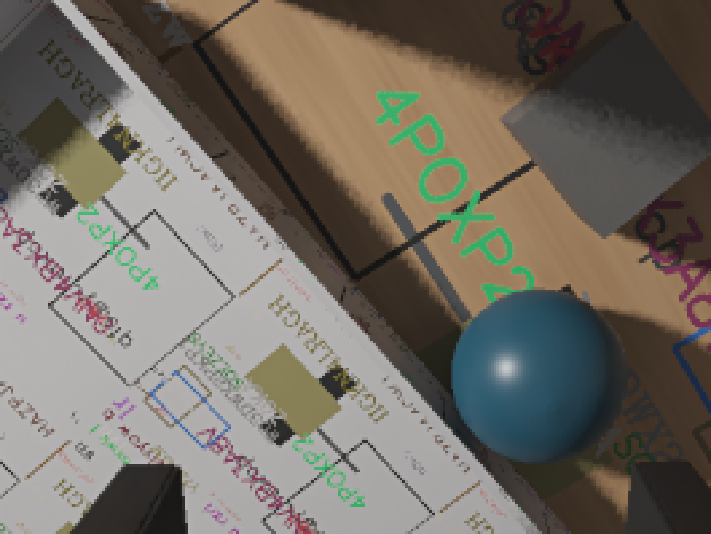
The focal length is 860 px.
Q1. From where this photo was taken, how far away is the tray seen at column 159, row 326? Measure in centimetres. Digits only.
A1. 23

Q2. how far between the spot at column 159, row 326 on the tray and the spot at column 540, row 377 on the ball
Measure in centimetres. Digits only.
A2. 10.3

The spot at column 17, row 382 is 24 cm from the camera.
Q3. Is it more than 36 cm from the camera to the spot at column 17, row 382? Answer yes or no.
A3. no

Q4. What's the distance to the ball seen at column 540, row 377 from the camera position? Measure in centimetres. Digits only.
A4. 18.9

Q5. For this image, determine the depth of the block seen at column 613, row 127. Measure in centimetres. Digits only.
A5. 18.6

